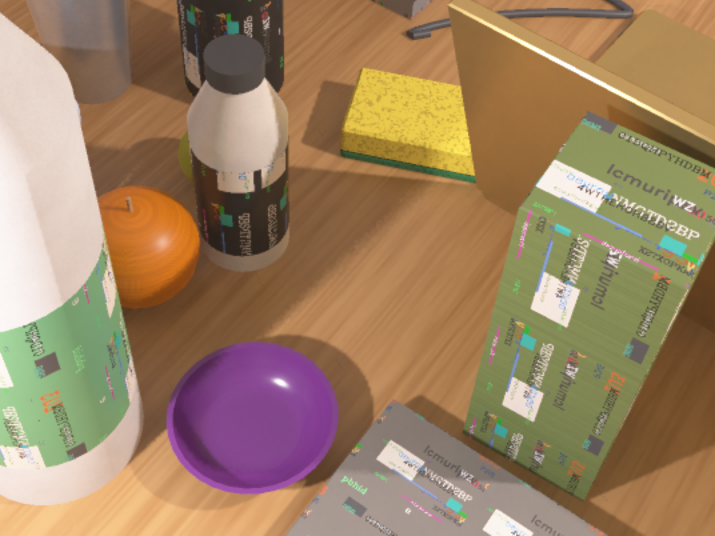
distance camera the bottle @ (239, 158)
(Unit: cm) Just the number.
55.6

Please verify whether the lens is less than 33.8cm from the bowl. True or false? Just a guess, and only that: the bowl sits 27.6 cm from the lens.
false

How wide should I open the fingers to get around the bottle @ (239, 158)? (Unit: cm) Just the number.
5

